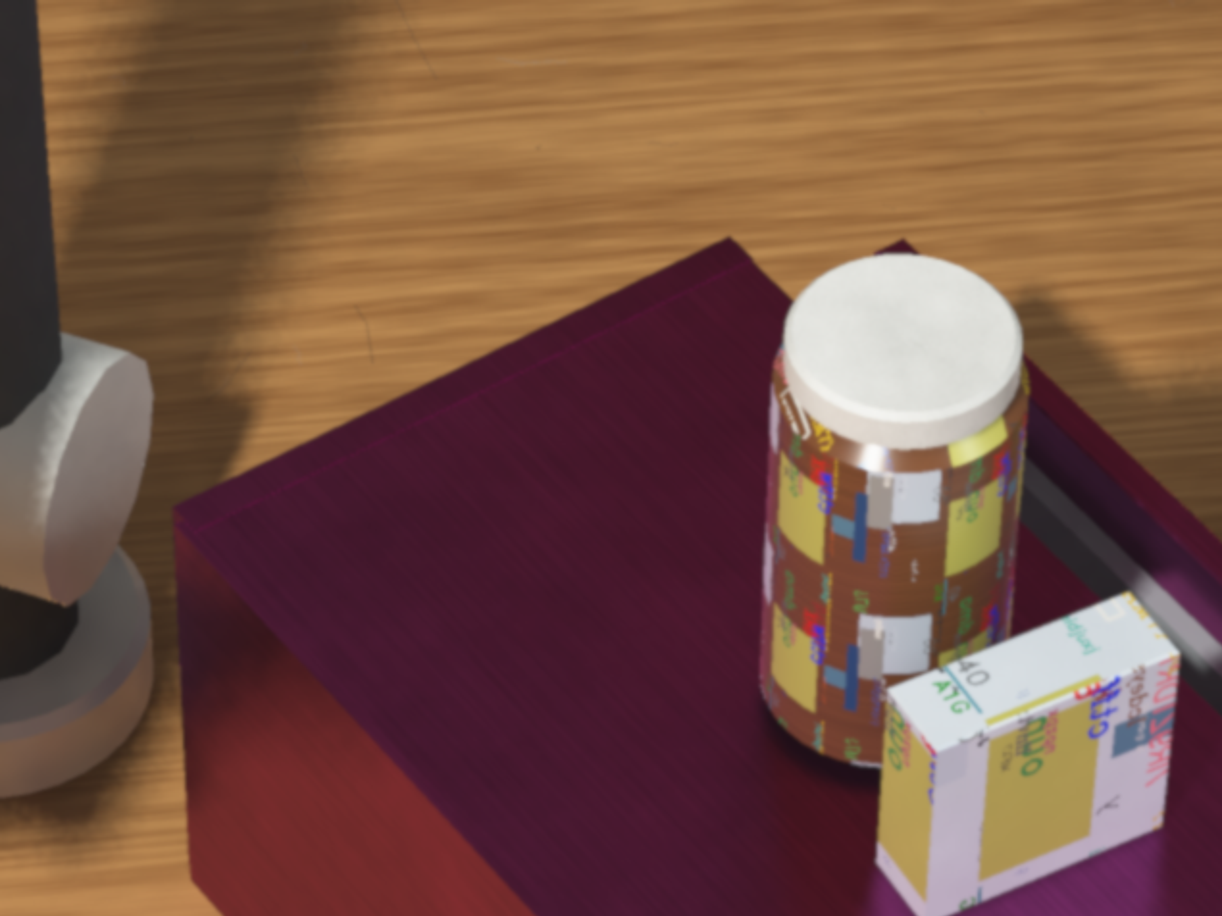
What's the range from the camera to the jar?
2.07 m
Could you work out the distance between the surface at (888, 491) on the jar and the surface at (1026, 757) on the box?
0.09 m
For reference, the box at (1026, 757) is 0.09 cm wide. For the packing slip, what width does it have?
0.09 cm can't be right. It looks like about 0.09 m.
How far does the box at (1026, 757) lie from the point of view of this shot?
2.09 m
